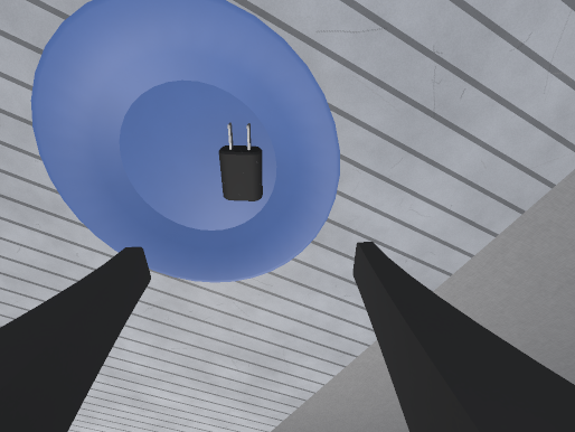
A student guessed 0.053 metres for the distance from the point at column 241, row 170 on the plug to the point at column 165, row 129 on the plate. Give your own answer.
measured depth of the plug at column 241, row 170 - 0.189 metres
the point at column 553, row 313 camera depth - 1.351 metres
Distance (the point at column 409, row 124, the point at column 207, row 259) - 0.195 metres
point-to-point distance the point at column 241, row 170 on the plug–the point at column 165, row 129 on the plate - 0.063 metres
